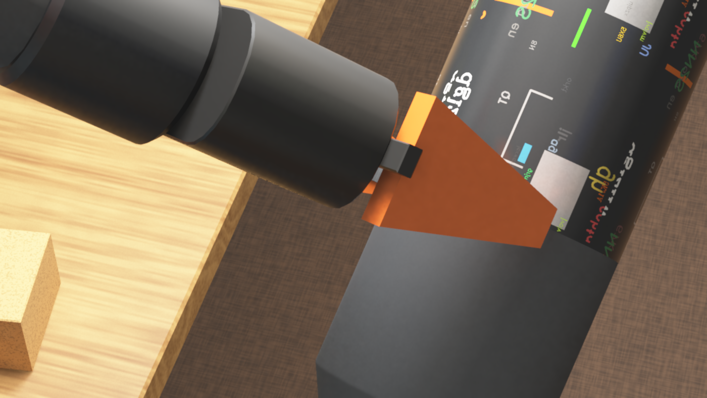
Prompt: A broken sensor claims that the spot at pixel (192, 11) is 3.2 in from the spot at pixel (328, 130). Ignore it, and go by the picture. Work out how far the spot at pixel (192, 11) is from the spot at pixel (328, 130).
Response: About 2.3 in

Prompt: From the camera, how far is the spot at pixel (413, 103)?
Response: About 21.4 in

